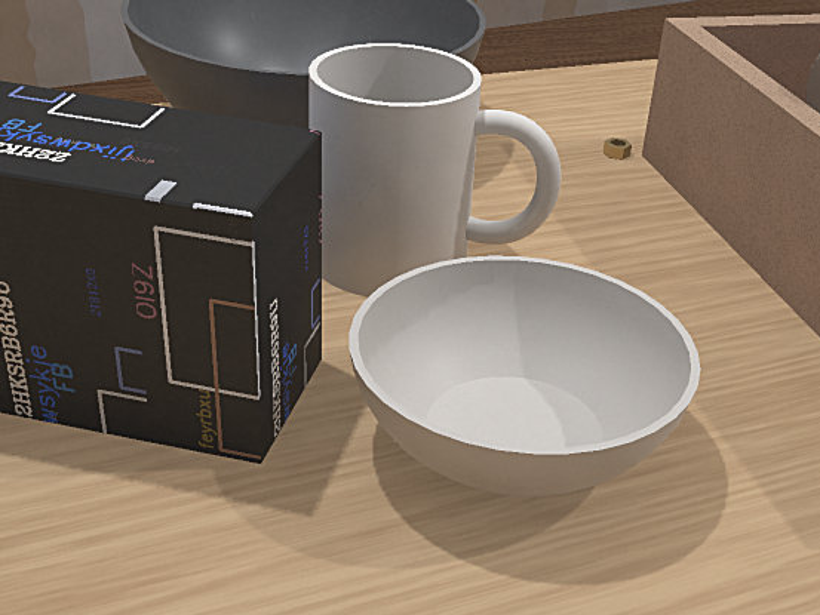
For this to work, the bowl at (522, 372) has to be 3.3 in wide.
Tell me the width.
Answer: 4.4 in
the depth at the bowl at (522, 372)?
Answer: 16.7 in
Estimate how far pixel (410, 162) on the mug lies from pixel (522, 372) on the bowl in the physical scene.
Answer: 3.7 in
